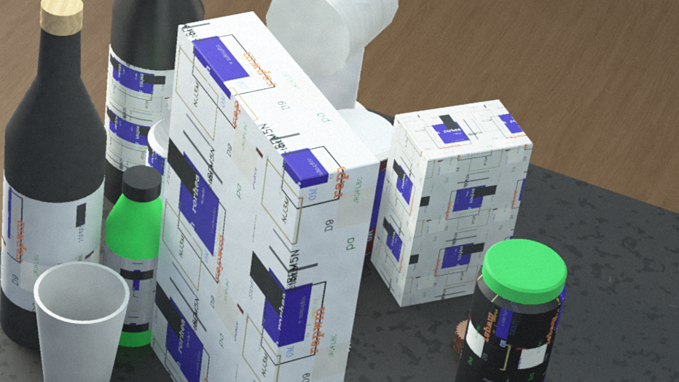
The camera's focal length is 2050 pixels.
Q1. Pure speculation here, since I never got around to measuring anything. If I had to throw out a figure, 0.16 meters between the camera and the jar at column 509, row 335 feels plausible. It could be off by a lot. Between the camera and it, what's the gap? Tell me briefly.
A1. That's 1.54 meters.

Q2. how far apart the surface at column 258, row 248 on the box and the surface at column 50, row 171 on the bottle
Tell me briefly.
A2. Roughly 0.19 meters in a straight line.

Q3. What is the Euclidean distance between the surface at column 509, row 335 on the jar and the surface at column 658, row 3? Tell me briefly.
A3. About 1.92 meters, straight-line.

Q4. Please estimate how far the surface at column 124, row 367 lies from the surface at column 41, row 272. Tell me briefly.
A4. Somewhere around 0.11 meters.

